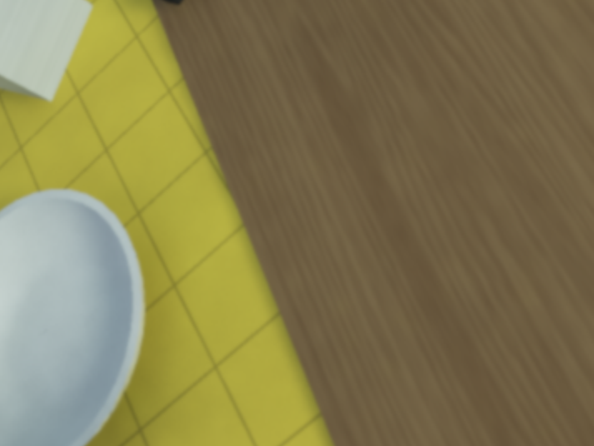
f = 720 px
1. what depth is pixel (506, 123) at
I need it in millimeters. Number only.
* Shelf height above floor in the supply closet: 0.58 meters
189
